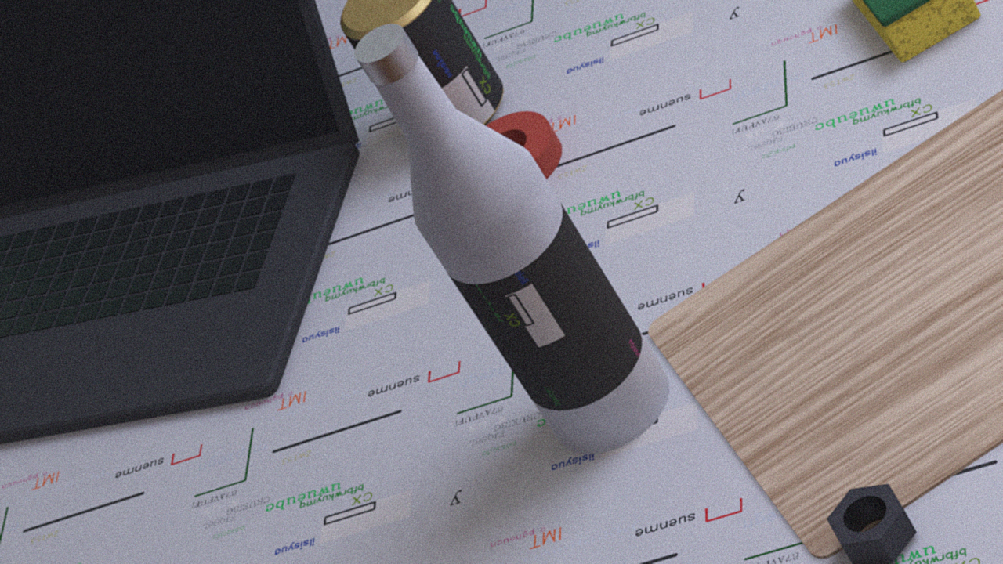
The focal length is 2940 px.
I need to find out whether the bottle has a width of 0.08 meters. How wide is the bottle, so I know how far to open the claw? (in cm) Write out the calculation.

Depth: about 165.3 cm
Endpoints: (446, 270), (559, 200)
Size in the image = sqrt((559 - 446)^2 + (270 - 200)^2) = 133 px
Physical size = depth * size in the image / focal length = 165.3 * 133 / 2940 = 7.5 cm
